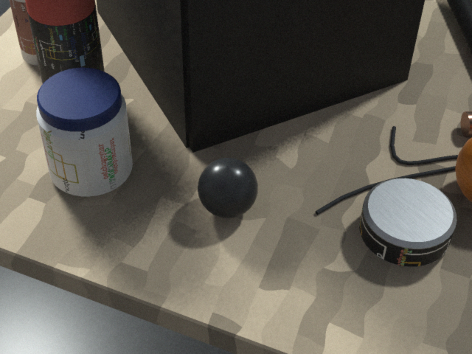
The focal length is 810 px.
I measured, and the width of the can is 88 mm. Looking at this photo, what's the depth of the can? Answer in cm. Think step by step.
Actual size = 8.8 cm (given)
Edge pixels: (362, 207), (451, 237)
Size in pixels = √((451 - 362)² + (237 - 207)²) = 94 px
Depth = focal length × actual size / size in pixels = 810 × 8.8 / 94 = 75.8 cm
